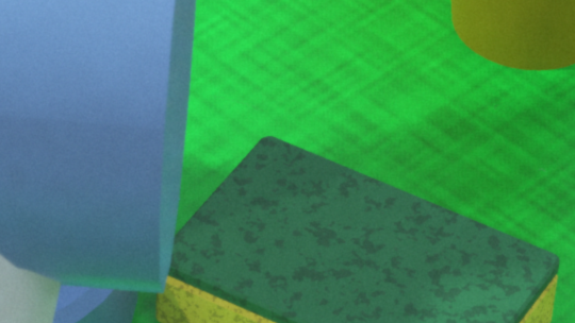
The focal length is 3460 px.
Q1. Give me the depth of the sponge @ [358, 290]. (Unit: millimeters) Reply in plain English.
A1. In camera coordinates, the sponge @ [358, 290] has a depth of 1031 mm.

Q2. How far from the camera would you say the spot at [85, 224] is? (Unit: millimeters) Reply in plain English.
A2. Along the camera's viewing axis, the spot at [85, 224] is 658 mm out.

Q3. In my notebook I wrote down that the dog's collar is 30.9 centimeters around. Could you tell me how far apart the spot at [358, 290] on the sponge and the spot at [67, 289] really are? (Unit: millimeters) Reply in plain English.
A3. Between the spot at [358, 290] on the sponge and the spot at [67, 289], the distance is 87 mm.

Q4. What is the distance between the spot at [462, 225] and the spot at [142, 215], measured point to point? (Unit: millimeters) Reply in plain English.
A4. Measured in 3D, the distance from the spot at [462, 225] to the spot at [142, 215] is 408 mm.

